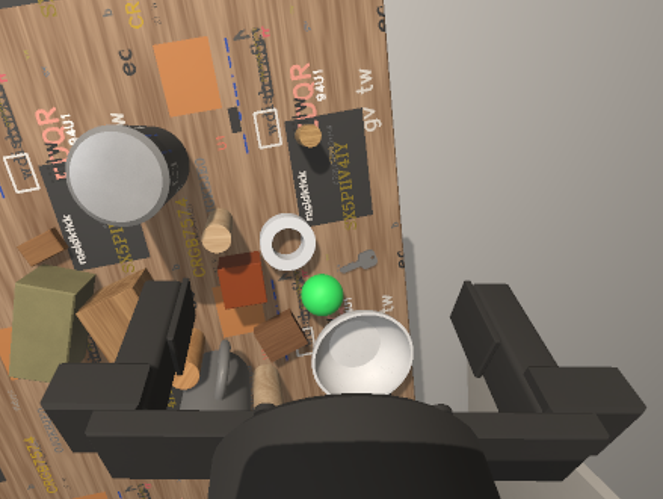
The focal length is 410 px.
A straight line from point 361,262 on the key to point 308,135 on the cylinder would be 14.5 centimetres long.
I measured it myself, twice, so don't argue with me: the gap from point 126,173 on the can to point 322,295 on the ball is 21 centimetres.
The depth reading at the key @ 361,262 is 43.4 centimetres.
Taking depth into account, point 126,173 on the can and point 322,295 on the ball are 21 centimetres apart.
